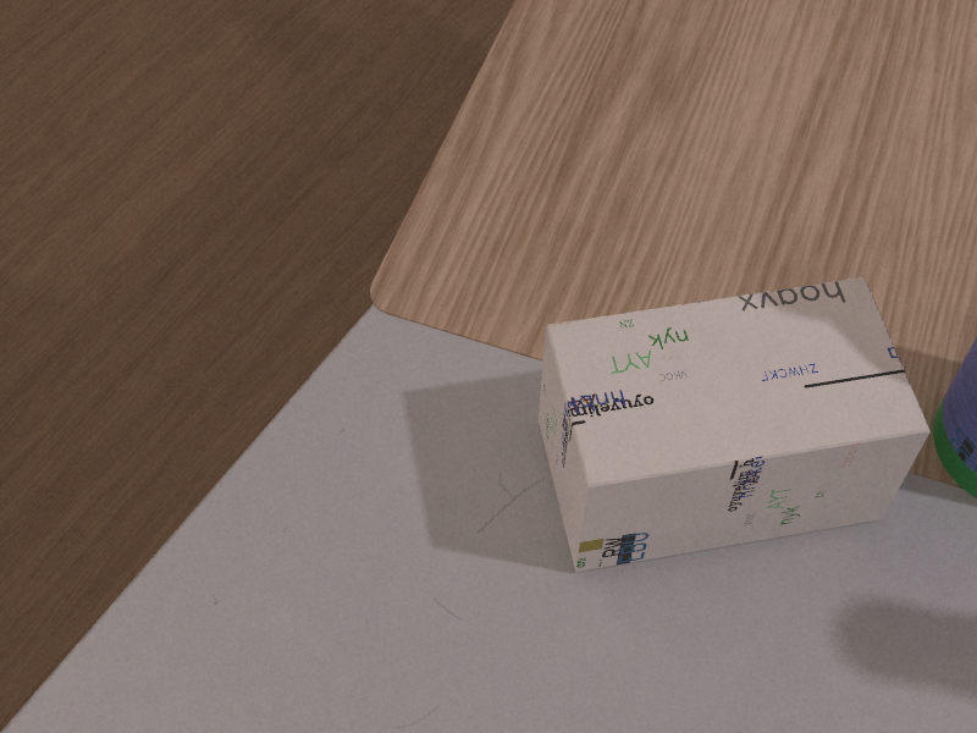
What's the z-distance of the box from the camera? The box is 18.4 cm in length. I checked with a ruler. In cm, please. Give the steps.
Physical size = 18.4 cm (given)
Endpoints: (546, 451), (911, 388)
Size in pixels = √((911 − 546)² + (451 − 388)²) = 370 px
Focal length ≈ 1370 px
Depth = focal length × physical size / size in pixels = 1370 × 18.4 / 370 = 68.1 cm
